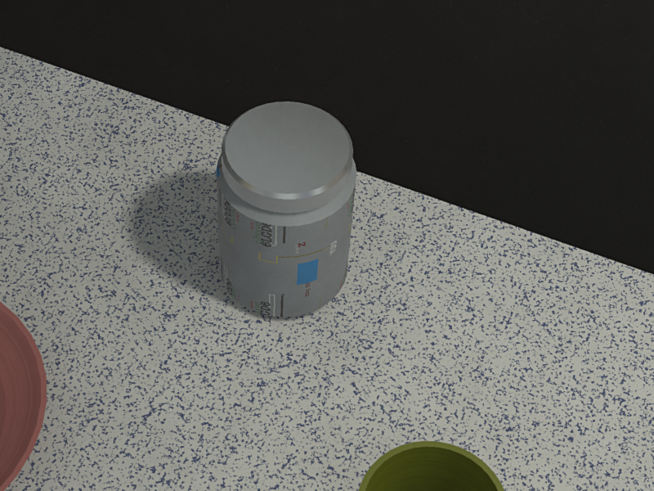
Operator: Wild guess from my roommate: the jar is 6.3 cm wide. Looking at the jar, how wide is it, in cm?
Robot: For the jar, the width is 7.2 cm.
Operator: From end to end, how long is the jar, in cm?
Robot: Along its longest axis, the jar measures 12.2 cm.
